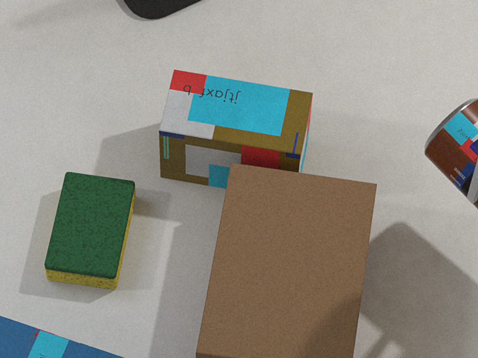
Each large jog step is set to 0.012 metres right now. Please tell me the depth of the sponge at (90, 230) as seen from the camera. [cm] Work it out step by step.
Real size ≈ 6.4 cm
Endpoints: (53, 222), (127, 238)
Size in pixels = sqrt((127 - 53)^2 + (238 - 222)^2) = 76 px
Focal length ≈ 1860 px
Distance = focal length * real size / size in pixels = 1860 * 6.4 / 76 = 156.6 cm
